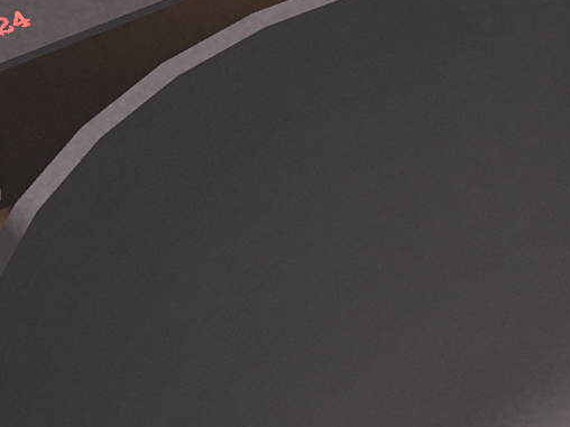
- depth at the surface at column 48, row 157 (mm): 470
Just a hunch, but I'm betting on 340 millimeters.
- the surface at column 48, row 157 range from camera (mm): 470
